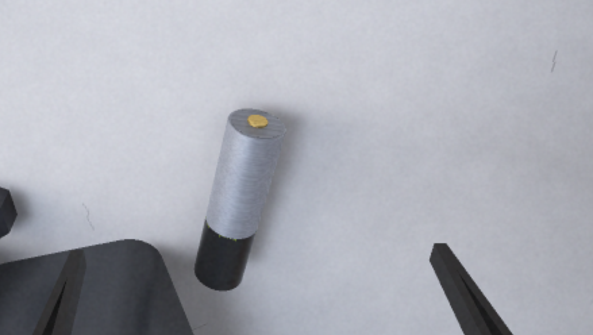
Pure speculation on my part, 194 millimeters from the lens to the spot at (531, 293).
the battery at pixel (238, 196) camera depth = 169 millimeters.
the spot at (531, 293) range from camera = 243 millimeters.
